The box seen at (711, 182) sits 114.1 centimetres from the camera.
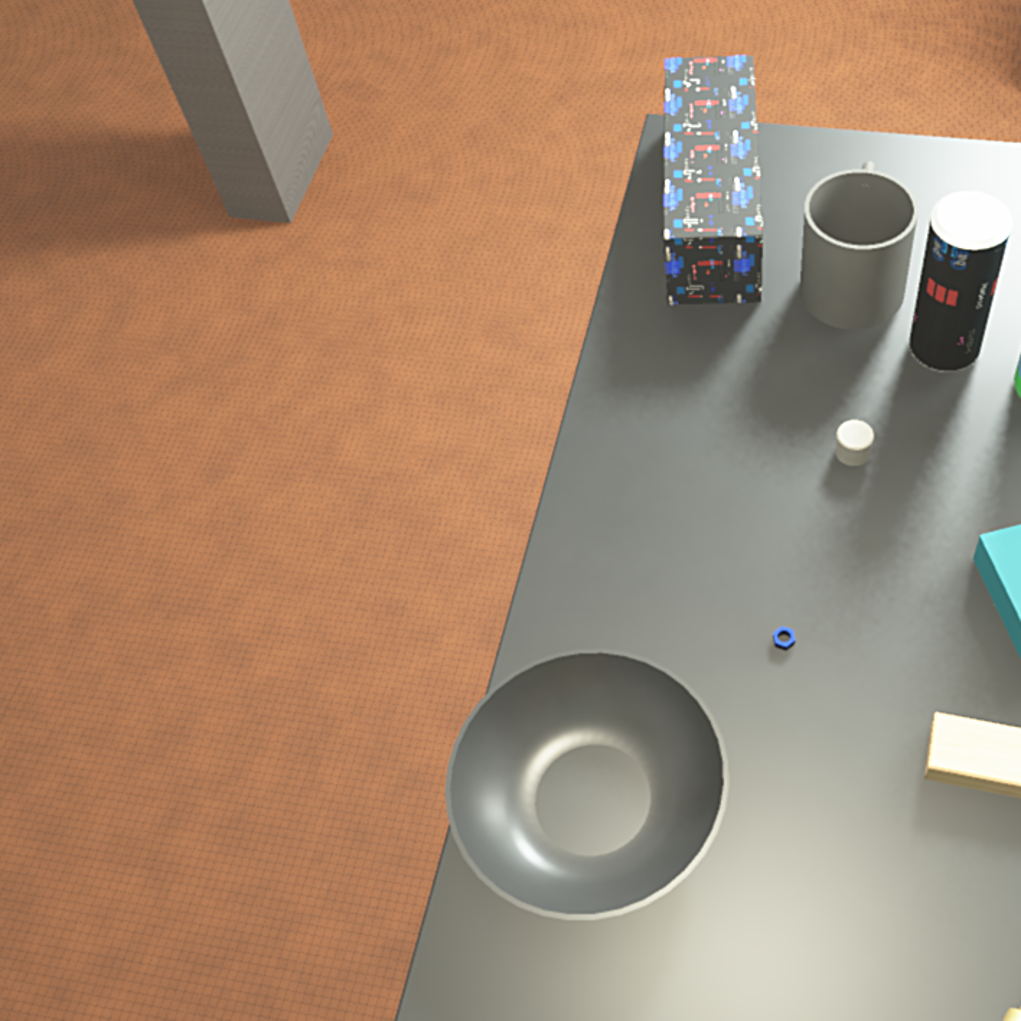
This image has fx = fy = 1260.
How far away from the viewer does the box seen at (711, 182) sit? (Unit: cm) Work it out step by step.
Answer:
Depth ≈ 114.1 cm (as stated)
Answer: 114.1 cm
